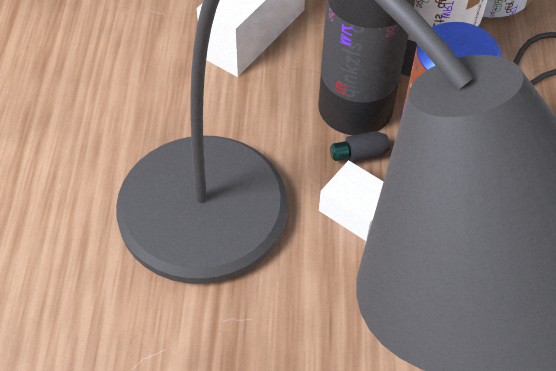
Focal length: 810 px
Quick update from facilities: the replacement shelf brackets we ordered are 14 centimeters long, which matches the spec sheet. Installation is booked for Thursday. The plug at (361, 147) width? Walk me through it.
Depth ~ 60.6 cm
Edge pixels: (357, 135), (362, 160)
Size in pixels = sqrt((362 - 357)**2 + (160 - 135)**2) = 25 px
Physical size = depth * size in pixels / focal length = 60.6 * 25 / 810 = 1.9 cm
